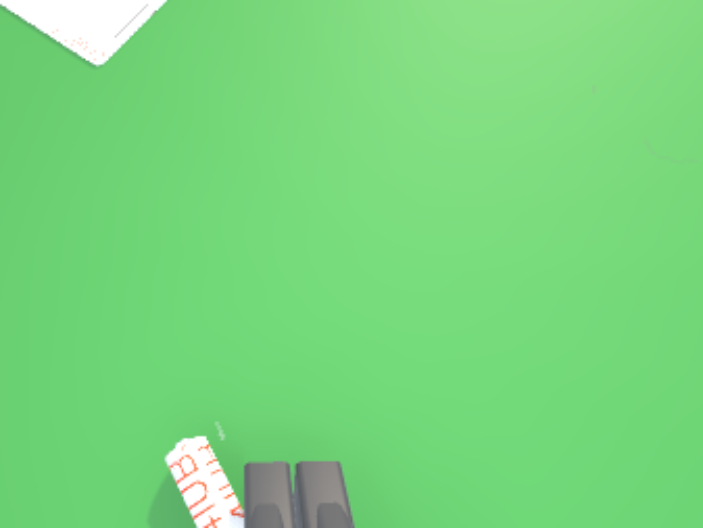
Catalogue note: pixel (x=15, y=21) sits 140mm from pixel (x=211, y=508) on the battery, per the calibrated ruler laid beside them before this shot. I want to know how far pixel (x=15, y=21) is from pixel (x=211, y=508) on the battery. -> 140mm
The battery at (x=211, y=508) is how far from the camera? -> 82mm
